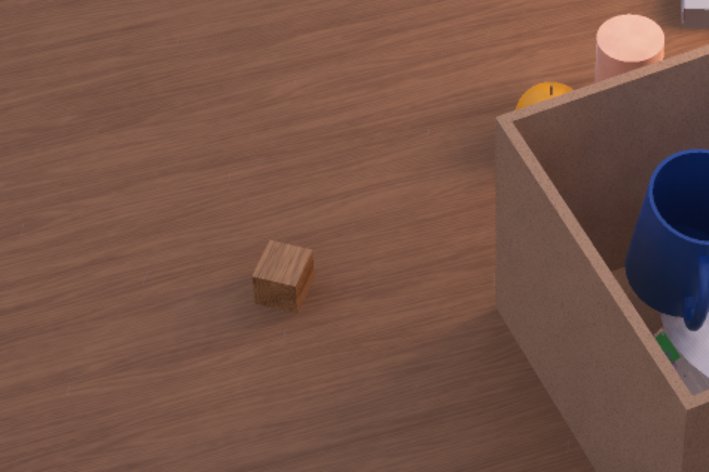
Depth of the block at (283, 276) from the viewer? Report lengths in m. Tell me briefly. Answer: Approximately 2.05 m.
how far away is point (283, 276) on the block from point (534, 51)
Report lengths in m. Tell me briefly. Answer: Looks like 0.35 m.
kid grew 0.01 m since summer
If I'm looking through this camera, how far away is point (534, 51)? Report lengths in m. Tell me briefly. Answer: It's roughly 2.26 m from the lens.
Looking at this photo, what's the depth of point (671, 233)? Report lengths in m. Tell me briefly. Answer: The depth is 1.83 m.
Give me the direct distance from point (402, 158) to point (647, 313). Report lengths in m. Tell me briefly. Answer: Approximately 0.26 m.
